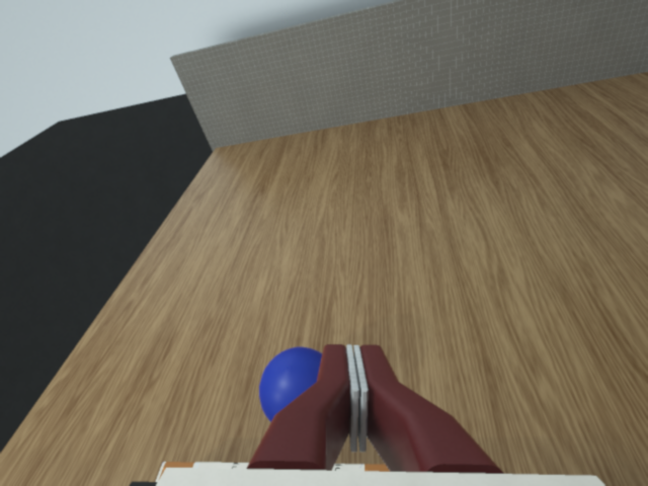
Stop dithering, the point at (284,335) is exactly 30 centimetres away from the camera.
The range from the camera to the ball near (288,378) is 21.1 centimetres.
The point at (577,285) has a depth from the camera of 27.4 centimetres.
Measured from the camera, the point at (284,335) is 30 centimetres away.
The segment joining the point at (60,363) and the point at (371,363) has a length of 136.8 centimetres.
